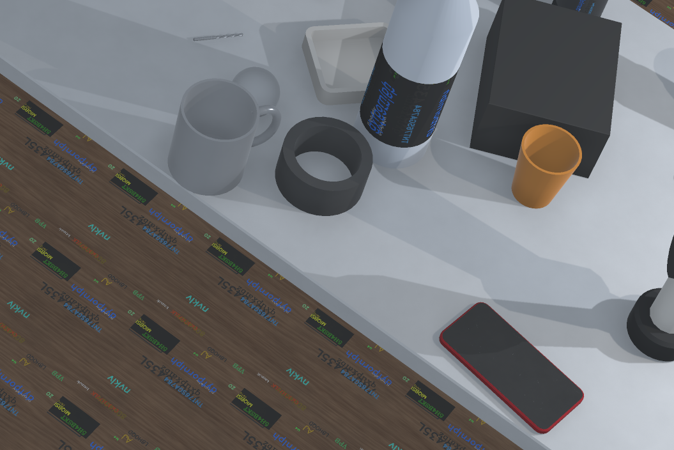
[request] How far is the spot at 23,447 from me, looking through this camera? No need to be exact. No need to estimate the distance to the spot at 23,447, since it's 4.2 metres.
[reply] 4.2 metres
